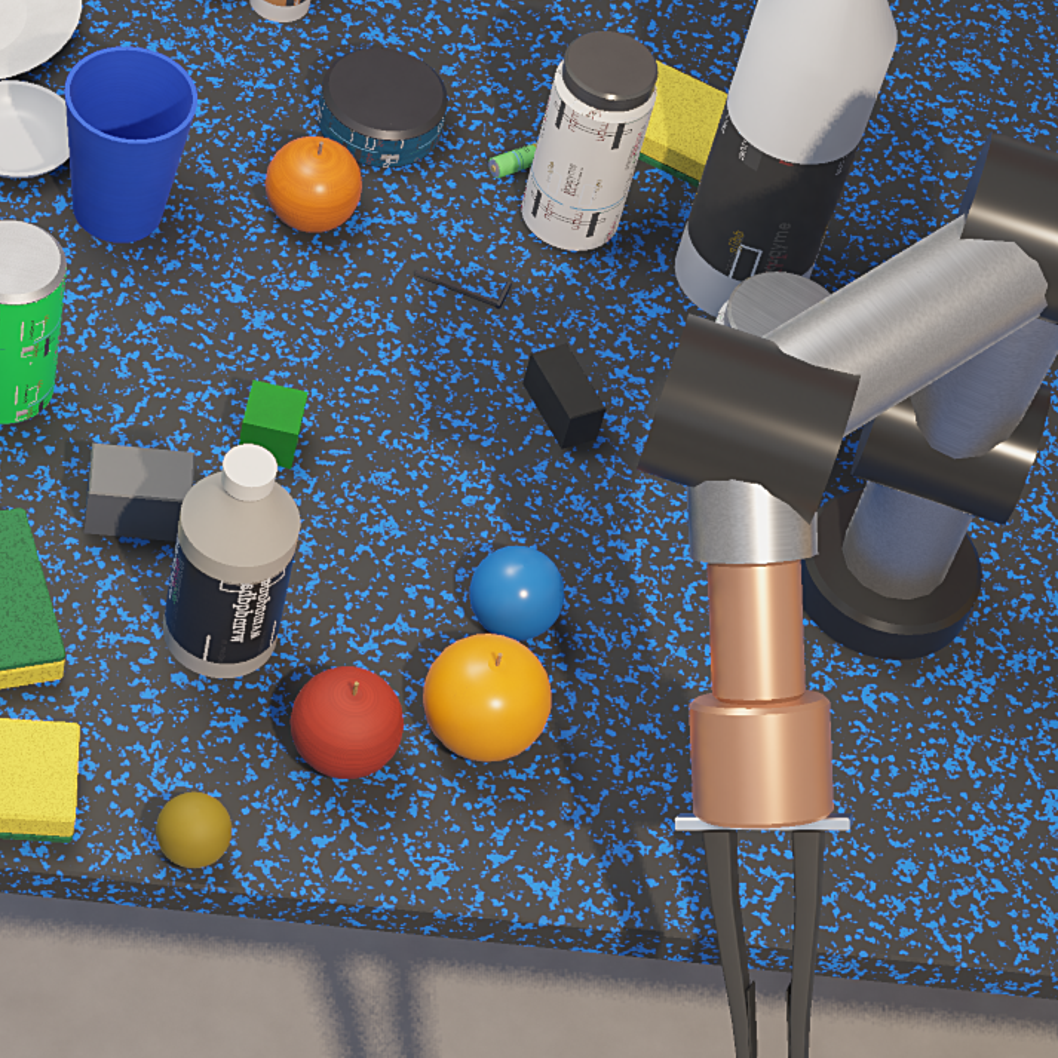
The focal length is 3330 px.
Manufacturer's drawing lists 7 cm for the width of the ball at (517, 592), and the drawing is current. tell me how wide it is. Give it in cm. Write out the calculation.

True size = 7.0 cm (your figure)
So the width is 7.0 cm.
